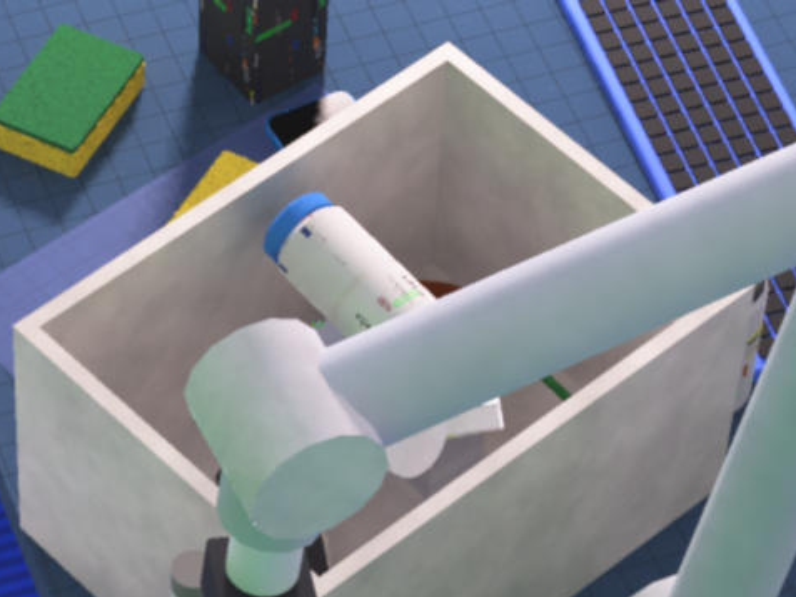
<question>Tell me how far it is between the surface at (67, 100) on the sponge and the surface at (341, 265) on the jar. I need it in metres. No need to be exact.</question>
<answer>0.4 m</answer>
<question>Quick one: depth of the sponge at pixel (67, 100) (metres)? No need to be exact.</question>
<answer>3.2 m</answer>
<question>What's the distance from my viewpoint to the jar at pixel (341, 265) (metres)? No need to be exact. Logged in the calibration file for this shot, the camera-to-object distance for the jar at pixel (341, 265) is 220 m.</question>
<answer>Roughly 2.9 m. The 220 m figure must have the wrong number or unit.</answer>
